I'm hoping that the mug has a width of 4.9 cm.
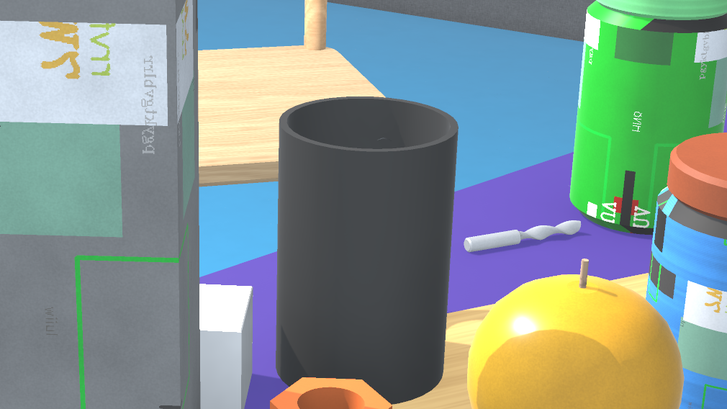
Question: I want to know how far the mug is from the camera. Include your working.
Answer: Actual size ≈ 6.7 cm
Edges: (277, 244), (450, 254)
Size in the image = sqrt((450 - 277)^2 + (254 - 244)^2) = 173 px
Focal length ≈ 1500 px
Distance from the camera = focal length * actual size / size in the image = 1500 * 6.7 / 173 = 58.1 cm
